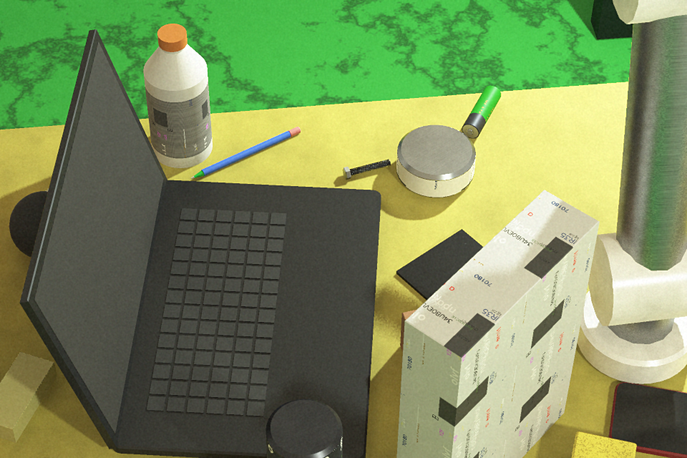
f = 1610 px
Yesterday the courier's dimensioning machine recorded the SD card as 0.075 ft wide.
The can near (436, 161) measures 0.3 ft across.
